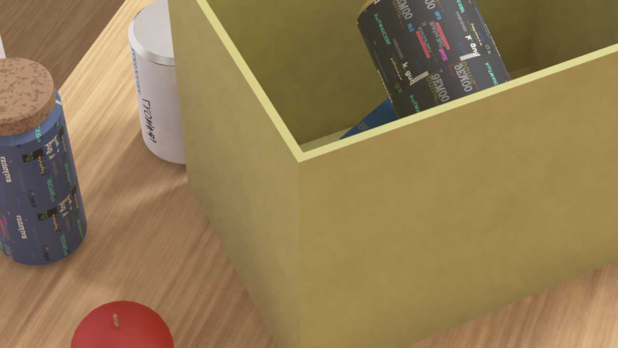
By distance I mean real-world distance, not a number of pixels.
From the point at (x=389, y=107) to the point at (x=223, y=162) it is 12.2 cm.
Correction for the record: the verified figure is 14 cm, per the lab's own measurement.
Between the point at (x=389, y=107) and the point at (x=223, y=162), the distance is 14 cm.
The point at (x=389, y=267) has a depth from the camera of 86.5 cm.
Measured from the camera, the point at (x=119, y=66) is 116.1 cm away.
